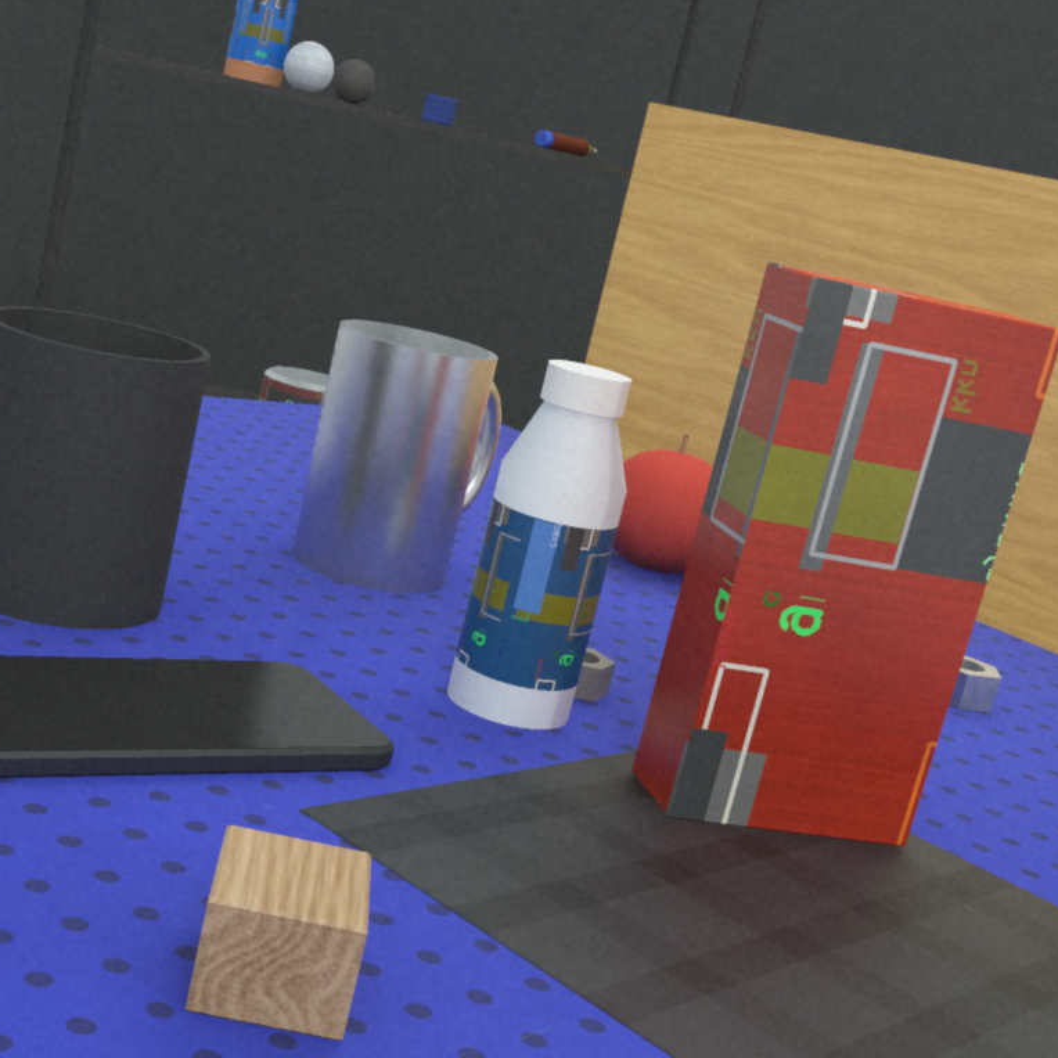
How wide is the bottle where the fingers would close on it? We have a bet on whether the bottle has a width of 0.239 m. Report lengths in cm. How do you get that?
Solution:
Depth ≈ 61.4 cm
Endpoints: (485, 529), (608, 560)
Size in the image = √((608 − 485)² + (560 − 529)²) = 127 px
Focal length ≈ 1720 px
Real size = depth × size in the image ÷ focal length = 61.4 × 127 ÷ 1720 = 4.5 cm
